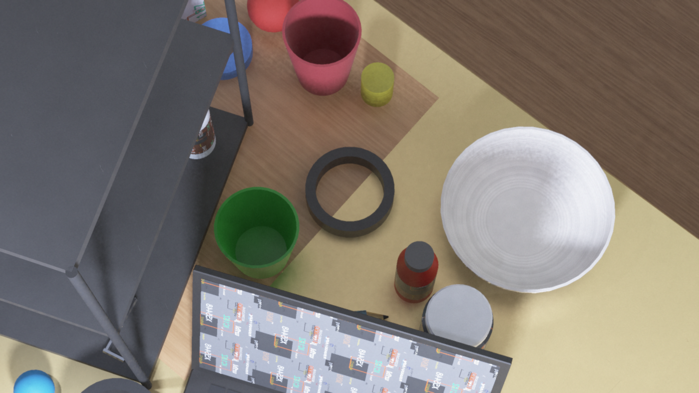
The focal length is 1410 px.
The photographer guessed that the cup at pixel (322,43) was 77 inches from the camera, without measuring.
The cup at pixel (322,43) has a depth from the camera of 63.8 inches.
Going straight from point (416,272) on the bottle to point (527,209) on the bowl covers 7.4 inches.
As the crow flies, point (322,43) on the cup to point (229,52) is 9.9 inches.
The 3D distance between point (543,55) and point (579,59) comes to 2.6 inches.
